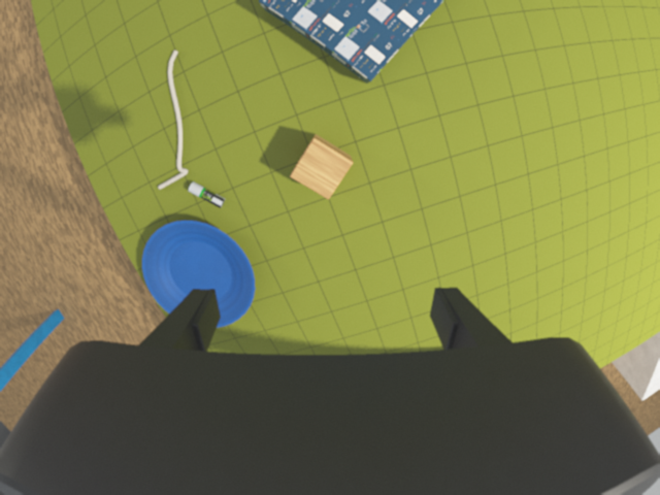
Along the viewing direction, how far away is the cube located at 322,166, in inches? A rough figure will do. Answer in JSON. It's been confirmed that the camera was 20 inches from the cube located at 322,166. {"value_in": 20}
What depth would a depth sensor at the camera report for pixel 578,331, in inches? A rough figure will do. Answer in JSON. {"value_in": 30}
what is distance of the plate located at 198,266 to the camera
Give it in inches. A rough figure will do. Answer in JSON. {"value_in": 26}
